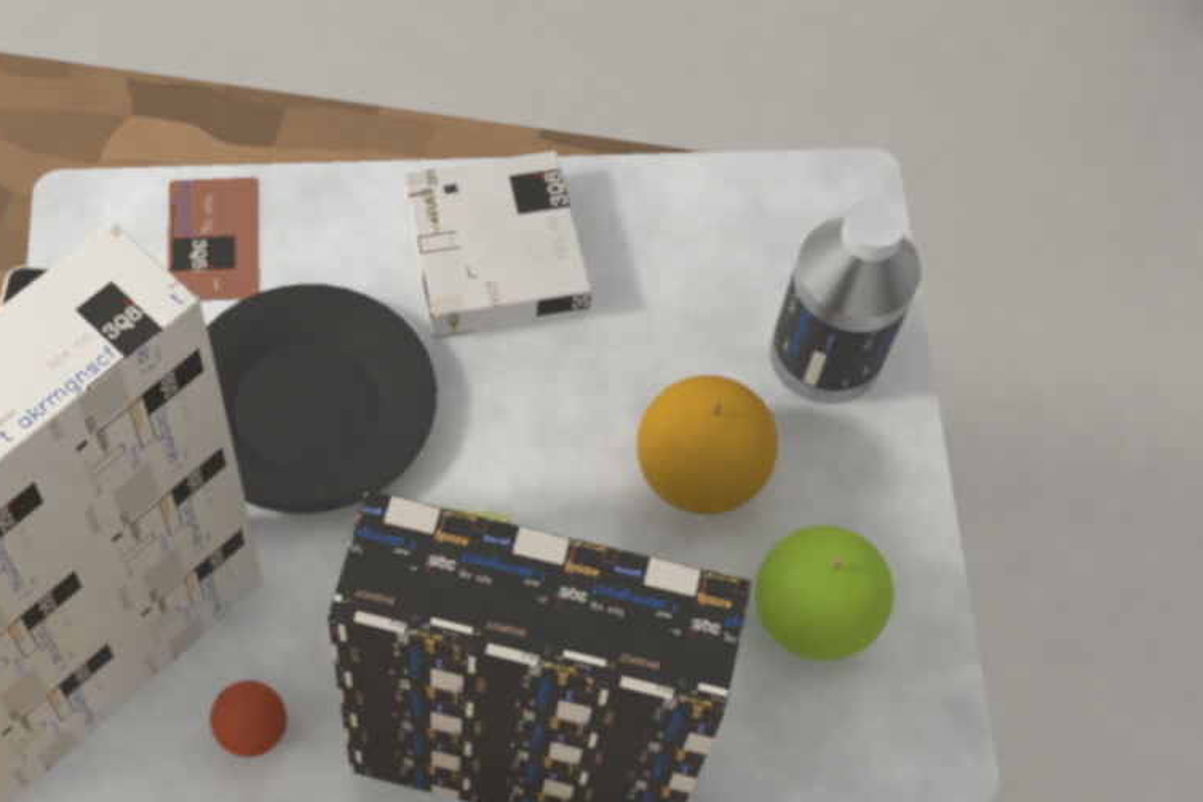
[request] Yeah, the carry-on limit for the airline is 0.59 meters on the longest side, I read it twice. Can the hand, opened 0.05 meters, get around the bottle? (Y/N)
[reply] N.
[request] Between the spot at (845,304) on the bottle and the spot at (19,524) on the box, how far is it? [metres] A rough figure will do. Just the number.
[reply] 0.45
